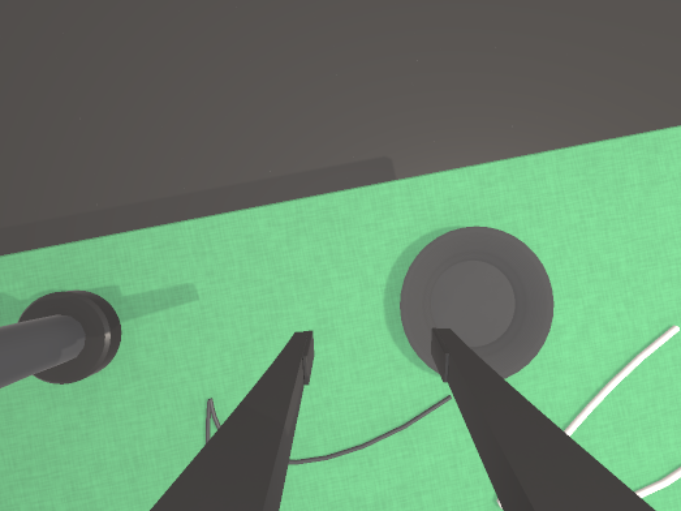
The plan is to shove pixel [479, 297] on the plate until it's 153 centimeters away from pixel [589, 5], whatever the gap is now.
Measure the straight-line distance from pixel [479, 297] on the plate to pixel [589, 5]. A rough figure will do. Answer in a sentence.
The Euclidean distance from pixel [479, 297] on the plate to pixel [589, 5] measures 130 centimeters.
